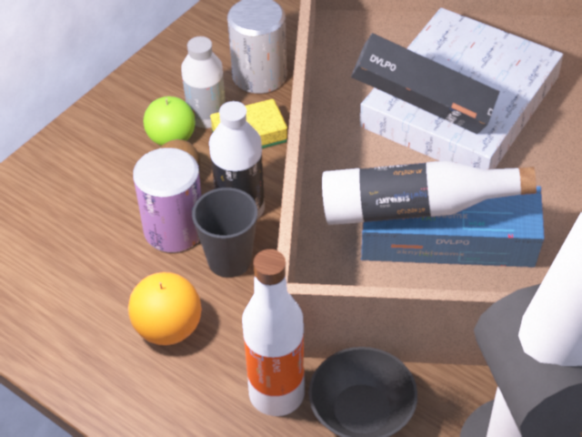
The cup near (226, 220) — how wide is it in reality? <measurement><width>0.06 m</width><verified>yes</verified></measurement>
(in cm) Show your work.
True size = 6.0 cm (as stated)
So the width is 6.0 cm.
